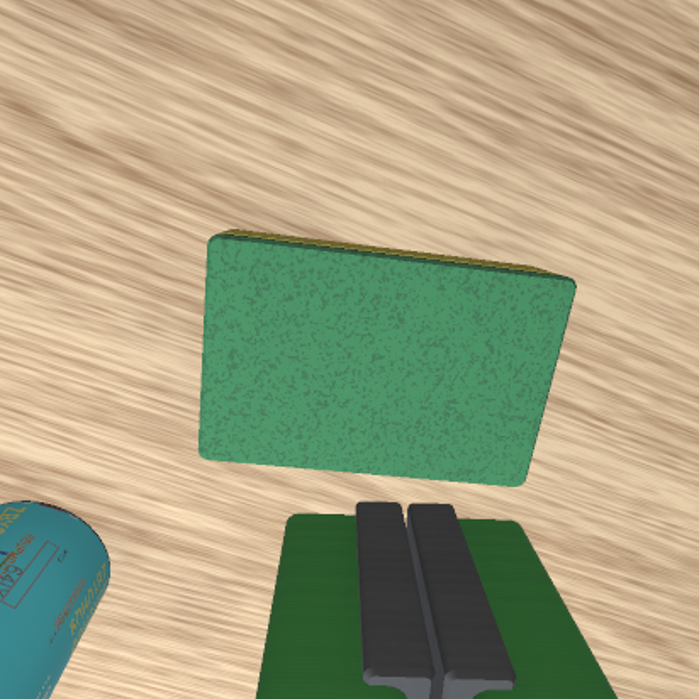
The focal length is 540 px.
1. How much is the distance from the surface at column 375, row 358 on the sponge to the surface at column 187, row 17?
Around 10.7cm.
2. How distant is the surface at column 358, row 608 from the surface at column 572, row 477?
About 16.9cm.
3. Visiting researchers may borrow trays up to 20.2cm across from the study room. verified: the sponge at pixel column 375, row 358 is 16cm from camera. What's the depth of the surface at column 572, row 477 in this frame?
That's 21.1cm.
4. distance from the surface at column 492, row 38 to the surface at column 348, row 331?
9.9cm
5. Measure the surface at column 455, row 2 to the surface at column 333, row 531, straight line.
I get 16.1cm.
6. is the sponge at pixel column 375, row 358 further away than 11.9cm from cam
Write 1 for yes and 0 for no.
1
